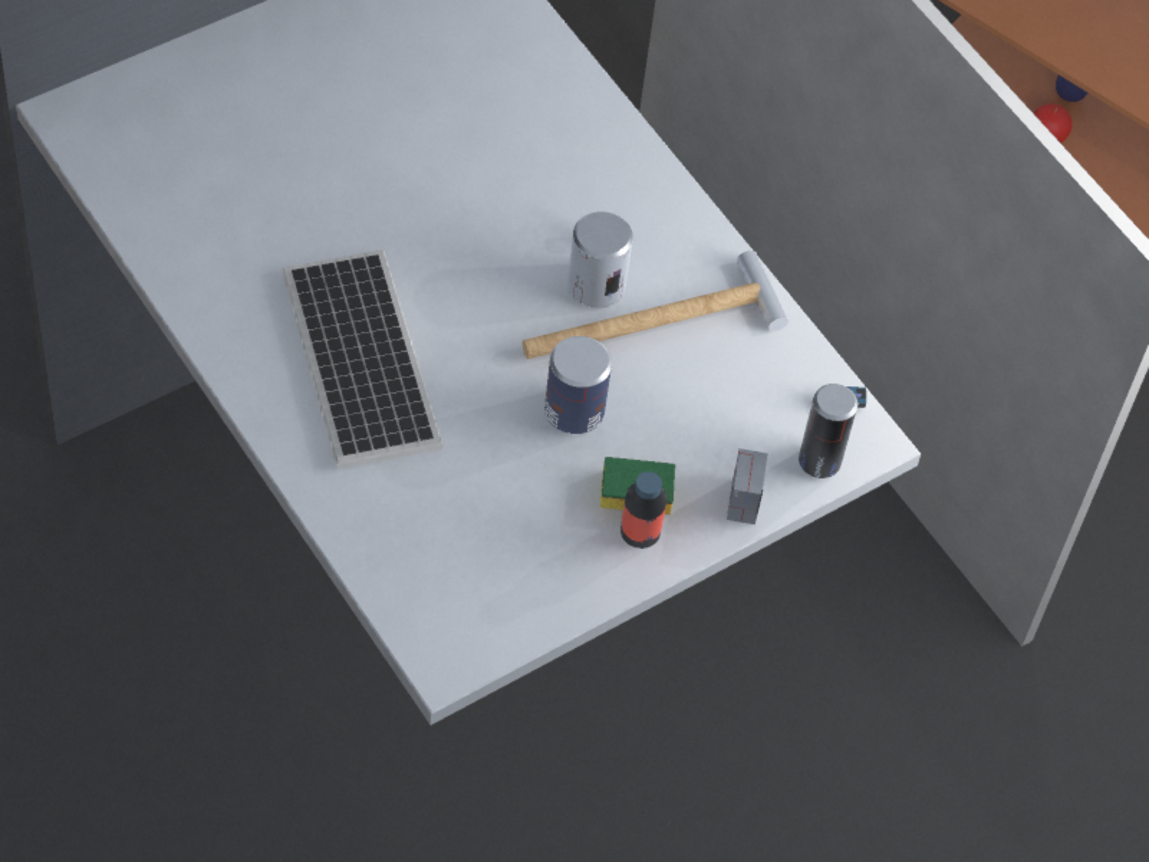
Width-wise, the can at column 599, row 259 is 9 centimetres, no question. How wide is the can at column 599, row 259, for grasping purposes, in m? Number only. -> 0.09
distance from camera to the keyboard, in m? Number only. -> 4.37
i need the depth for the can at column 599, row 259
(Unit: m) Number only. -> 4.37
